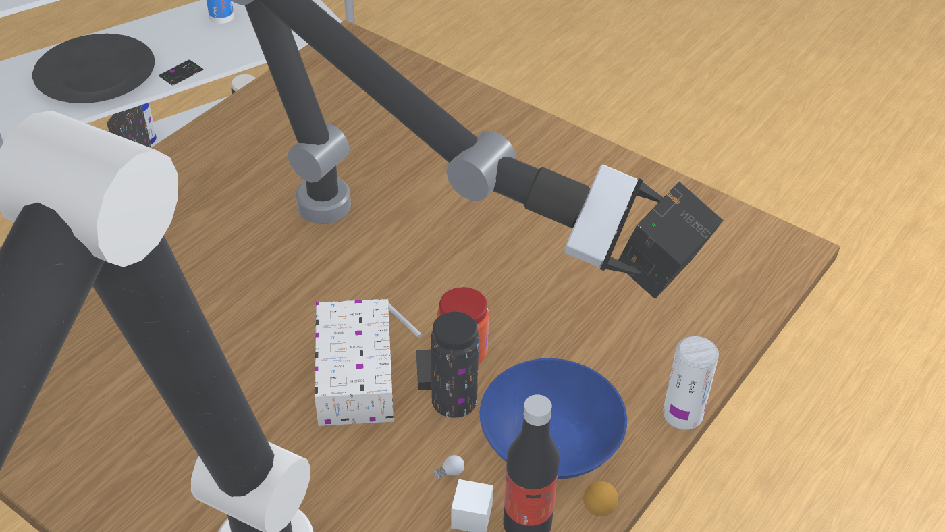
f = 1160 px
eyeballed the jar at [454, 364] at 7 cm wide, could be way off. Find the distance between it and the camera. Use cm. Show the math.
Actual size ≈ 5.8 cm
Opposite edges: (431, 364), (477, 364)
Size in pixels = 477 − 431 = 46 px
Depth = focal length × actual size ÷ size in pixels = 1160 × 5.8 ÷ 46 = 146.3 cm
